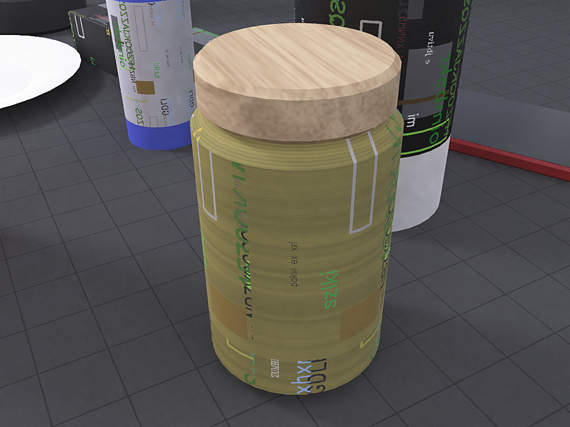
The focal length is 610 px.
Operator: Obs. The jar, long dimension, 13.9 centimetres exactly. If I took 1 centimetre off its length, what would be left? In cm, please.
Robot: 12.9
